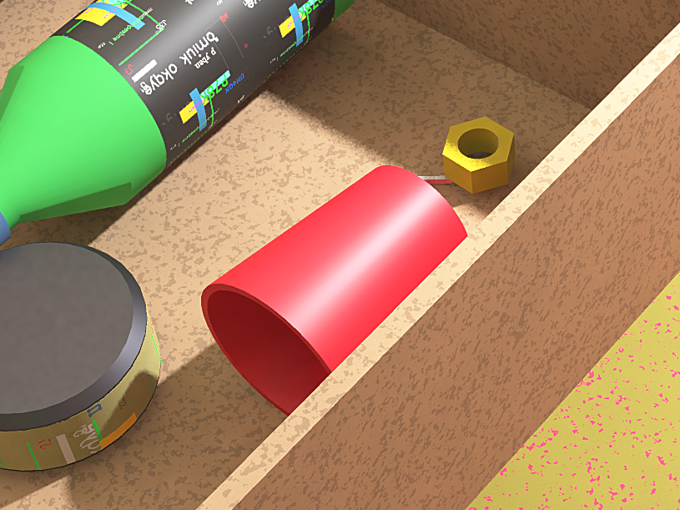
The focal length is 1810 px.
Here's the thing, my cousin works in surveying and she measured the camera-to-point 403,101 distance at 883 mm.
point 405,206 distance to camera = 747 mm
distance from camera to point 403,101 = 883 mm
